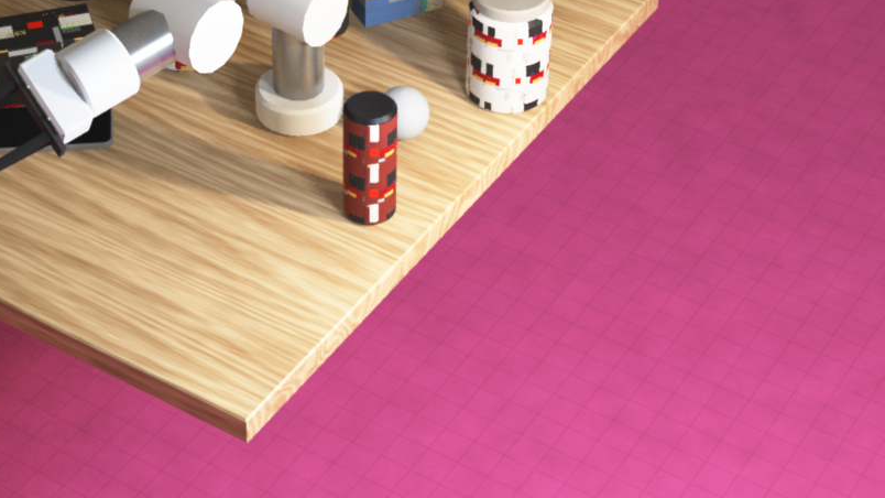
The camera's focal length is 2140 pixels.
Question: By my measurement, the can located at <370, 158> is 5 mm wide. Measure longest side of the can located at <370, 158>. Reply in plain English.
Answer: Maybe 14 centimetres.

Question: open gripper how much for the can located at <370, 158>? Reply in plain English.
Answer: 5 mm can't be right. It looks like about 5 centimetres.

